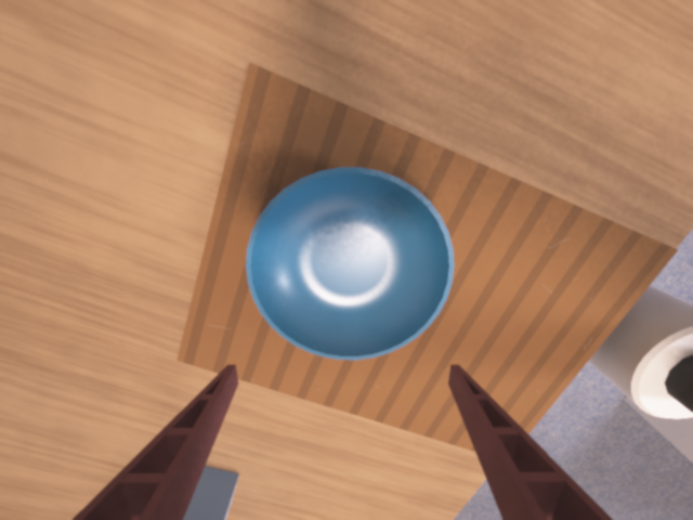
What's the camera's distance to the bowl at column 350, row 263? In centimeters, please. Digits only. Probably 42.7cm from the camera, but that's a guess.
21.9
